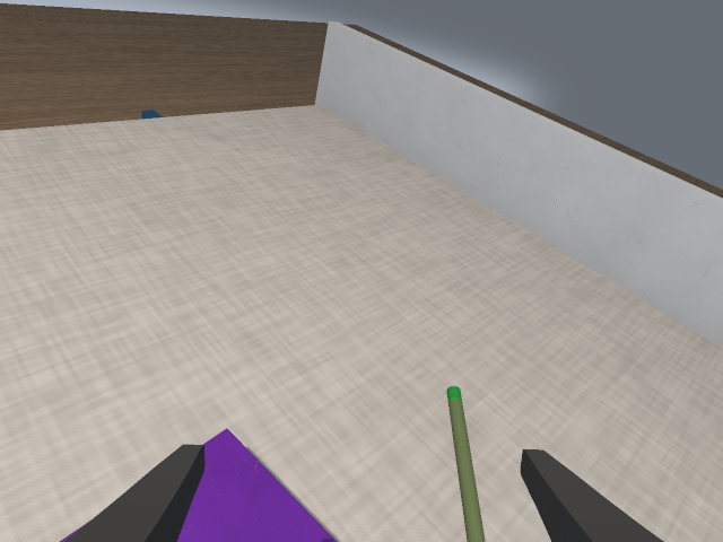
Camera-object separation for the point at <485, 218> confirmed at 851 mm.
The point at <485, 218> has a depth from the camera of 851 mm.
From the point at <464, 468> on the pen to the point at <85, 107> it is 3687 mm.
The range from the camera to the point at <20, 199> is 611 mm.
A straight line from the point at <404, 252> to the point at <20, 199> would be 495 mm long.
